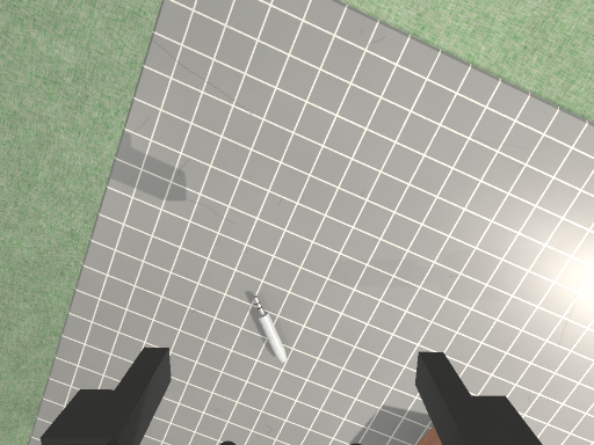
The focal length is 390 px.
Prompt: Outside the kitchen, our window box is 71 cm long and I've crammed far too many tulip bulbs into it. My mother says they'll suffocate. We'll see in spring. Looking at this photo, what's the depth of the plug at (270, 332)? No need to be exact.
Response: 26 cm.

